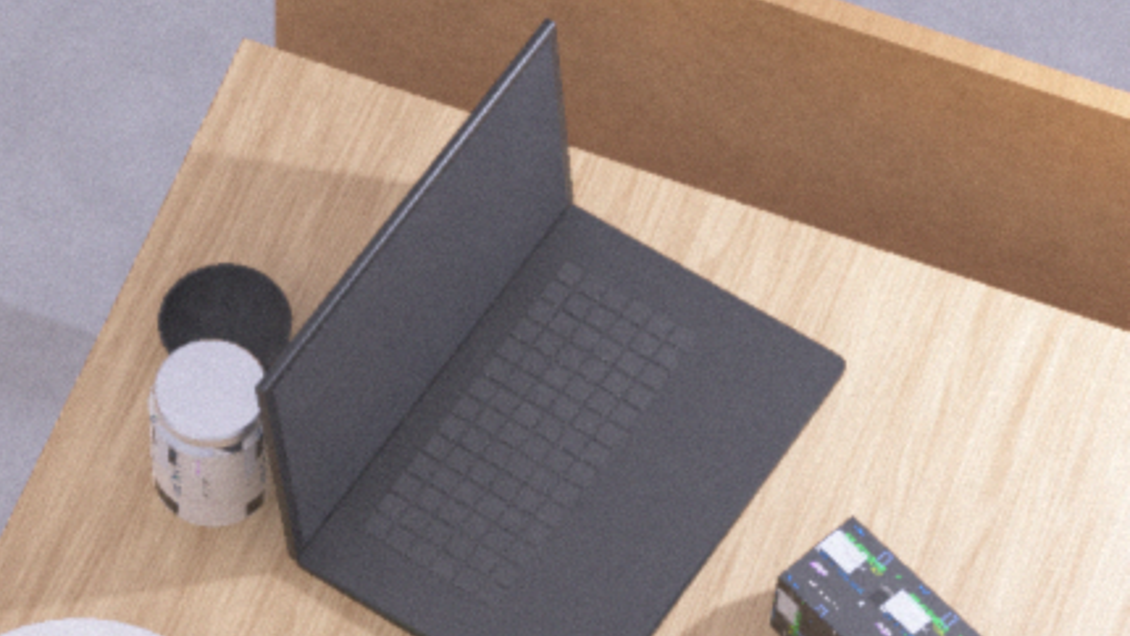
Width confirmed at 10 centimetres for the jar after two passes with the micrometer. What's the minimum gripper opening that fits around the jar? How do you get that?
Actual size = 10.0 cm (from the question)
There's nothing to calculate: the width is 10.0 cm.
